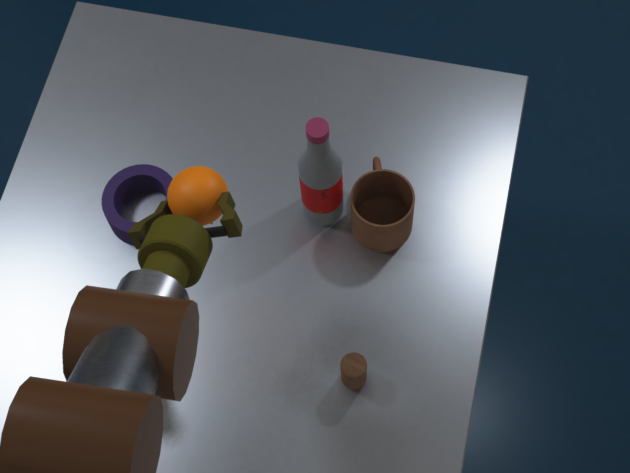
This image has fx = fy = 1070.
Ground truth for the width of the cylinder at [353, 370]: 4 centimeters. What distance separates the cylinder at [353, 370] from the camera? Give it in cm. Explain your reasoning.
Actual size = 4.0 cm (from the question)
Opposite edges: (340, 371), (366, 371)
Size in pixels = 366 - 340 = 26 px
Depth = focal length * actual size / size in pixels = 1070 * 4.0 / 26 = 164.6 cm
